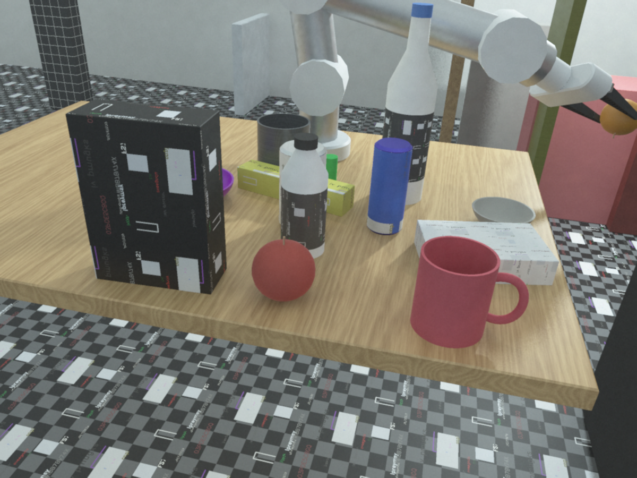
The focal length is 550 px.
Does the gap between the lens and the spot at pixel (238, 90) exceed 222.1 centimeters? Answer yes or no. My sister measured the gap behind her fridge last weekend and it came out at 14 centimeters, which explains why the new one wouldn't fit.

Yes.

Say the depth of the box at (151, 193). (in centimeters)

60 centimeters.

